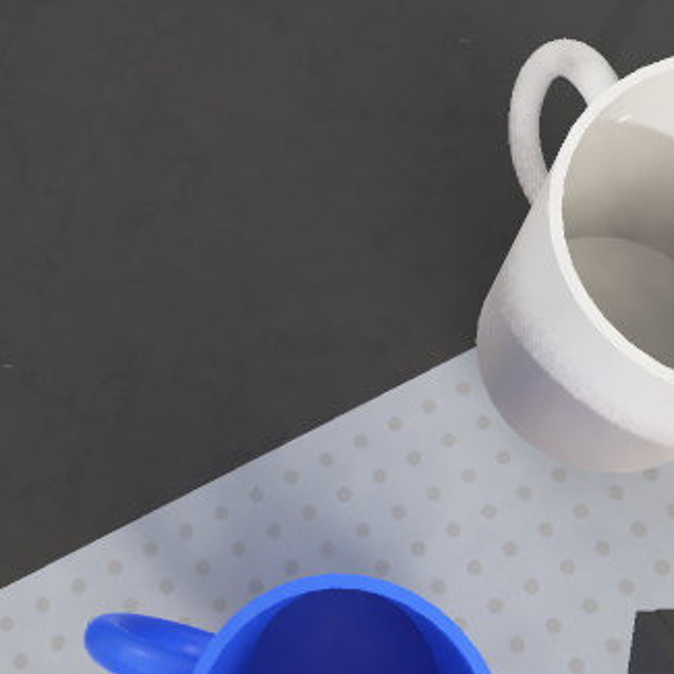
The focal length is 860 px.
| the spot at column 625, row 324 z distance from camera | 31.4 centimeters |
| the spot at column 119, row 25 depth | 35.6 centimeters |
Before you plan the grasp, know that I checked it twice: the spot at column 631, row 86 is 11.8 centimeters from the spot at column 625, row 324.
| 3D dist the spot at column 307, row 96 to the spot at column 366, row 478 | 15.5 centimeters |
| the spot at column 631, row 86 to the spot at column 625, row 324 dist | 11.8 centimeters |
